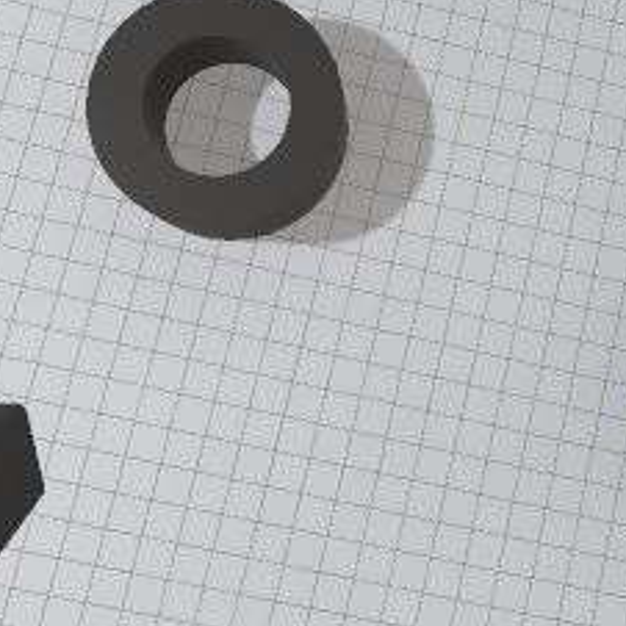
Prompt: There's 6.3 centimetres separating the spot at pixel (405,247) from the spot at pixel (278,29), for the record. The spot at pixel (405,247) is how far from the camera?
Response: That's 22.8 centimetres.

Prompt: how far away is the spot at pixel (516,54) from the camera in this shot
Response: Depth: 22.7 centimetres.

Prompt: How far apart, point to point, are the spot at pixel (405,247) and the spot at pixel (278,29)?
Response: The stated value is 6.3 centimetres.

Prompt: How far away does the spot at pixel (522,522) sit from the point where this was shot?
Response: 22.2 centimetres from the camera.

